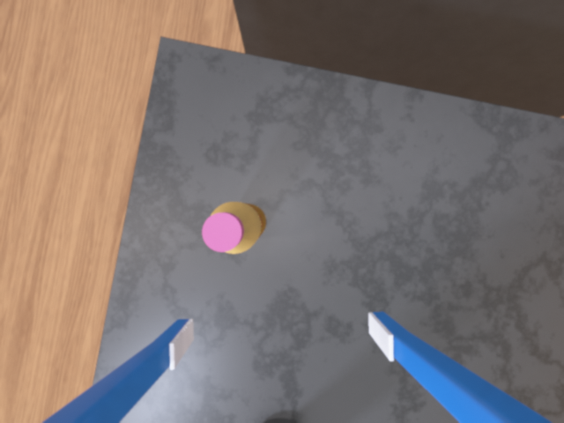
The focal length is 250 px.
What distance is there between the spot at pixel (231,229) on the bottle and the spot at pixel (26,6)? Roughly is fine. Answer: ~164 centimetres
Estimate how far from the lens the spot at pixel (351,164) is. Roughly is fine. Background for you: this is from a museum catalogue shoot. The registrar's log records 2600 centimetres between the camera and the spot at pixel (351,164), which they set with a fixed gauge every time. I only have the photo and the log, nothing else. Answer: It looks closer to 35 centimetres, so I'd double-check that 2600 centimetres.
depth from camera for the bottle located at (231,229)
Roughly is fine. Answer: ~19 centimetres
